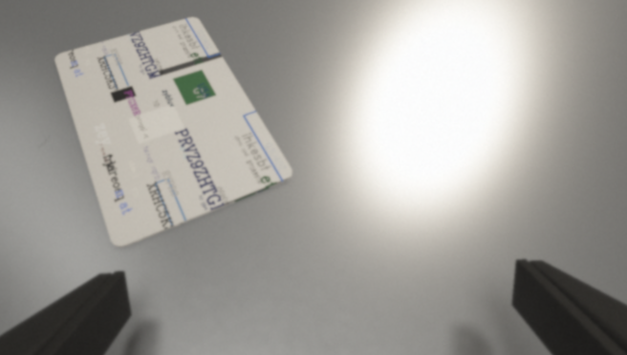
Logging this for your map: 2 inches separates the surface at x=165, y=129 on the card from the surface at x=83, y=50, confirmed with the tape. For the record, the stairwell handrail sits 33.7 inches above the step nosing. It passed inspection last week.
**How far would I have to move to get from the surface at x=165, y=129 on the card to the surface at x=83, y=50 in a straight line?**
2 inches

